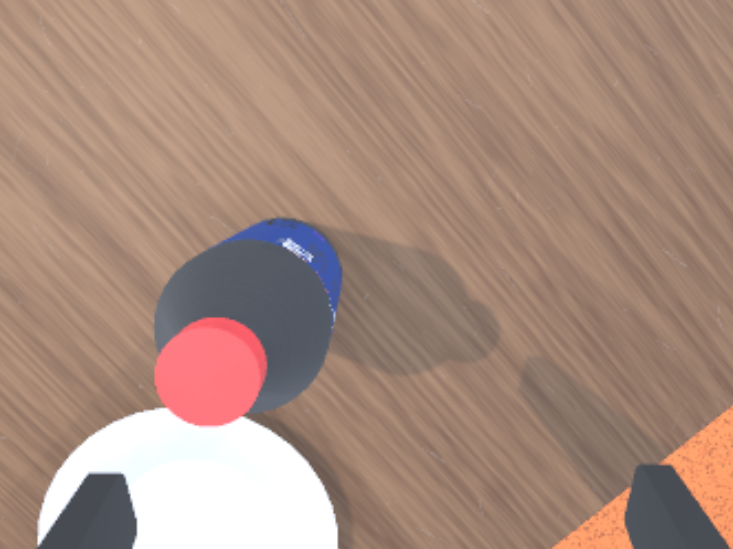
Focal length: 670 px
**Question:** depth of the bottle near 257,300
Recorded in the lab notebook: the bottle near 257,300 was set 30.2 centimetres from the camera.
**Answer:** That's given as 30.2 centimetres.

